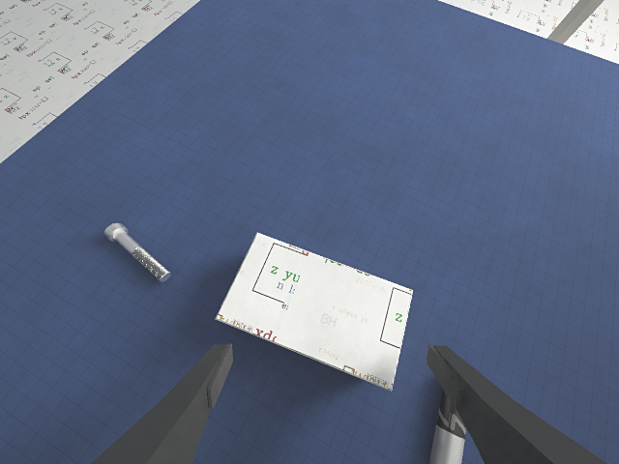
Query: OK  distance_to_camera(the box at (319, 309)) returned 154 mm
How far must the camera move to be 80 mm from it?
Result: 74 mm
